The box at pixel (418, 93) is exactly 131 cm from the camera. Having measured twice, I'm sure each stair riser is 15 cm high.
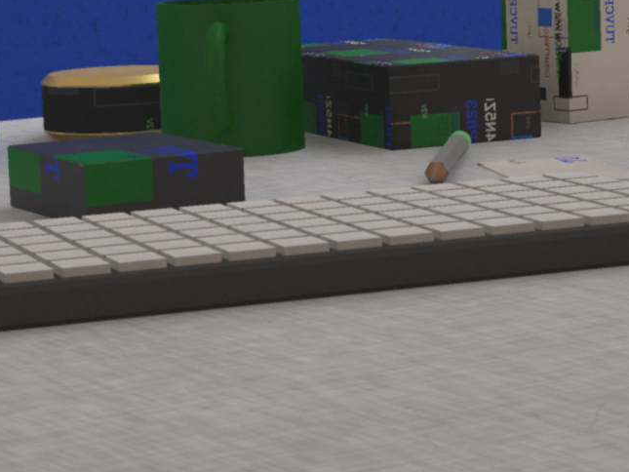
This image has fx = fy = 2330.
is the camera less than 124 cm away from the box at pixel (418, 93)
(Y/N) N
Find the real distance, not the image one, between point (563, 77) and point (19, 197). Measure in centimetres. Approximately 41 cm
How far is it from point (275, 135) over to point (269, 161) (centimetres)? Approximately 3 cm
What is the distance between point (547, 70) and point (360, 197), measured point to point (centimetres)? Approximately 46 cm
